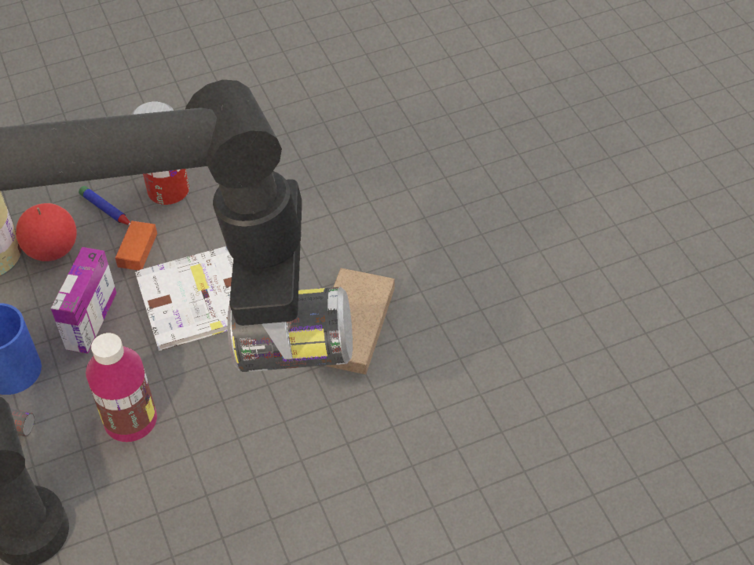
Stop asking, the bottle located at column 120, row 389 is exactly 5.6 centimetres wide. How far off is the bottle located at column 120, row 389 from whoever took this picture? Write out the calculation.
Physical size = 5.6 cm, as given
Edge pixels: (93, 396), (146, 378)
Size in the image = √((146 - 93)² + (396 - 378)²) = 56 px
Focal length ≈ 1180 px
Distance from the camera = focal length × physical size / size in the image = 1180 × 5.6 / 56 = 118.0 cm
